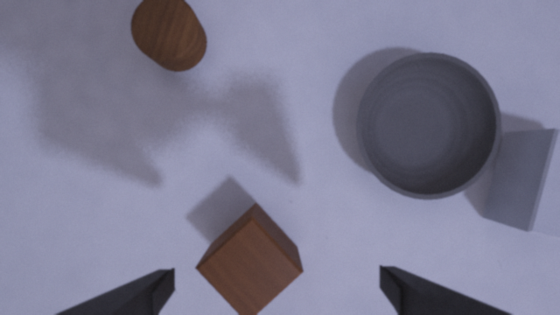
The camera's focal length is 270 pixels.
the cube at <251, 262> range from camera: 13.8 centimetres
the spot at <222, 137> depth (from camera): 17.5 centimetres
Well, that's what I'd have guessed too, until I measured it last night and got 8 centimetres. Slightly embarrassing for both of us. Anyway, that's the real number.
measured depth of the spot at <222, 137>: 8 centimetres
